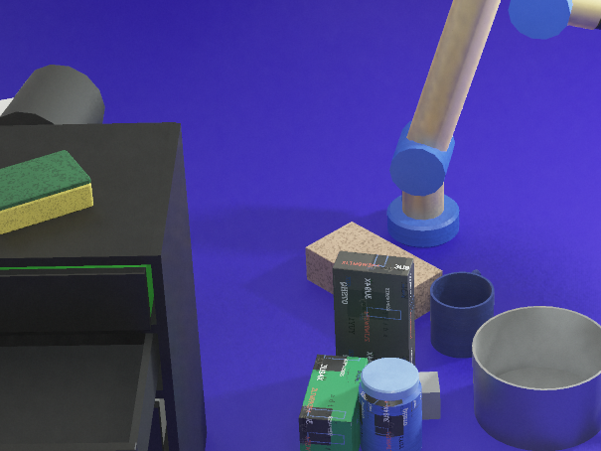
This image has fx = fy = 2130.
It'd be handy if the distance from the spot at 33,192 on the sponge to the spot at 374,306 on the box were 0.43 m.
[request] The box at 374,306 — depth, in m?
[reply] around 2.6 m
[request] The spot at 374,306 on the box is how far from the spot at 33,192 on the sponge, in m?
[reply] around 0.56 m
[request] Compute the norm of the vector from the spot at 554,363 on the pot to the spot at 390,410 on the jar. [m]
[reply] around 0.29 m
